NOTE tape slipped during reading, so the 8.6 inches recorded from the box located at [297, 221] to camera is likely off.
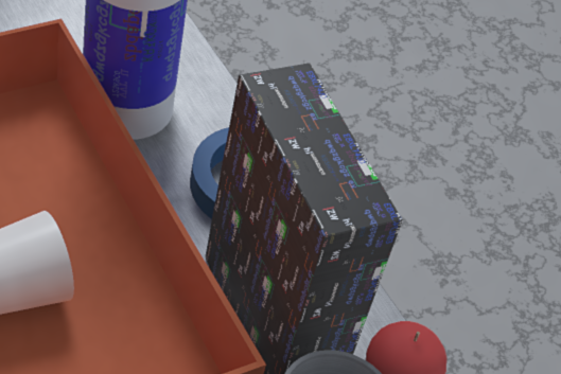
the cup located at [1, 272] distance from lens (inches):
34.8
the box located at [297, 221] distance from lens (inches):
31.5
